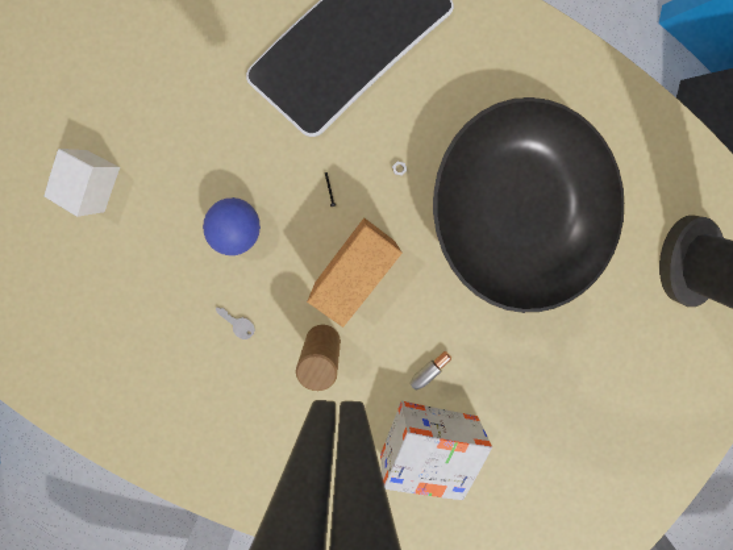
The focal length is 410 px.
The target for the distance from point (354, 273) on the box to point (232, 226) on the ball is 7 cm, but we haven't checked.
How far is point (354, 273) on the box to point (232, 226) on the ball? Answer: 8.9 cm
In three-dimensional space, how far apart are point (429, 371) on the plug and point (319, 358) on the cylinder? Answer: 10.4 cm
